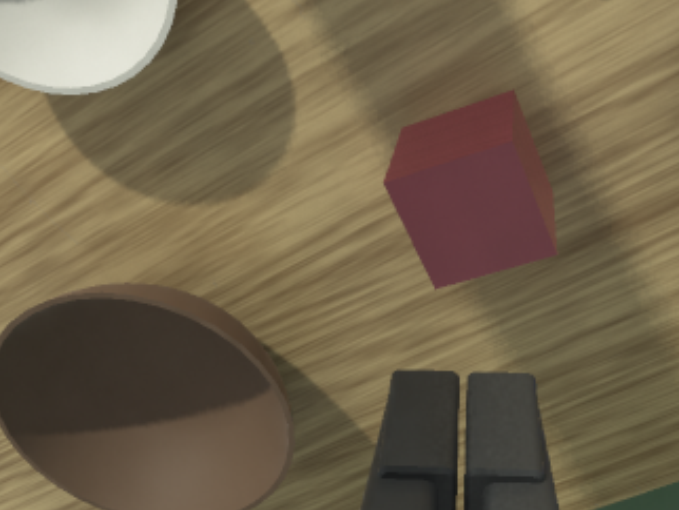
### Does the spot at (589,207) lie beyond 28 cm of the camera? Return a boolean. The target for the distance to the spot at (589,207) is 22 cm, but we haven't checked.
True.

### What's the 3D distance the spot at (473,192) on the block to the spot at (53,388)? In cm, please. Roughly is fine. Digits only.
26

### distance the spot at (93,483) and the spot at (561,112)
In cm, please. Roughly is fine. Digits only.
31

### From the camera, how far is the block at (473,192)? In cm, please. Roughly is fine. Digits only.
29

